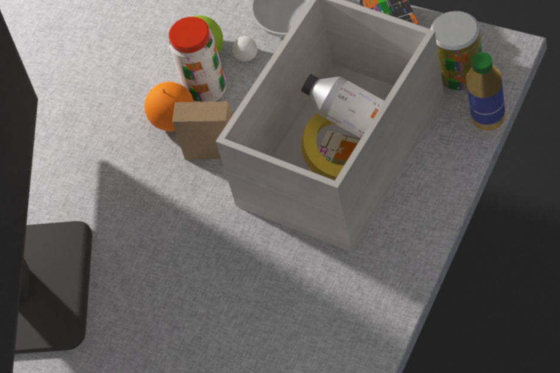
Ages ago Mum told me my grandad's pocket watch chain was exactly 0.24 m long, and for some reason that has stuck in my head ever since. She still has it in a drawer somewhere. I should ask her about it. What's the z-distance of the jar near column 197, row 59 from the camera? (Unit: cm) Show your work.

True size: about 6.6 cm
Endpoints: (176, 66), (217, 53)
Size in the image = sqrt((217 - 176)^2 + (66 - 53)^2) = 43 px
Focal length: about 1990 px
Distance from the camera = focal length * true size / size in the image = 1990 * 6.6 / 43 = 305.4 cm
